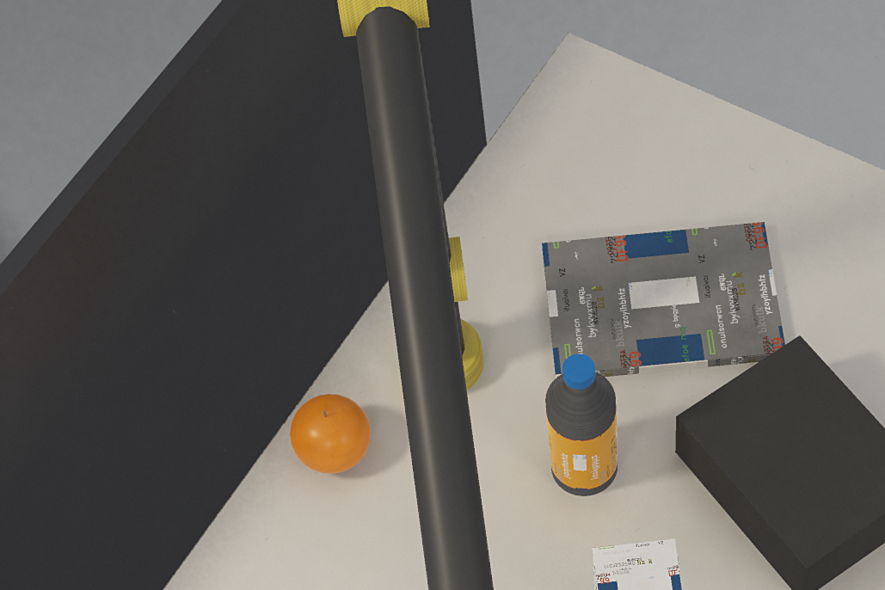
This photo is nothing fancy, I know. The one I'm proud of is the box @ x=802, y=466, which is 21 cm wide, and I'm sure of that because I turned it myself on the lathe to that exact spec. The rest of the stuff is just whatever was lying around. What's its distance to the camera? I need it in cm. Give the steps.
Real size = 21.0 cm (from the question)
Edge pixels: (731, 380), (874, 549)
Size in the image = √((874 − 731)² + (549 − 380)²) = 221 px
Focal length ≈ 2120 px
Depth = focal length × real size / size in the image = 2120 × 21.0 / 221 = 201.4 cm
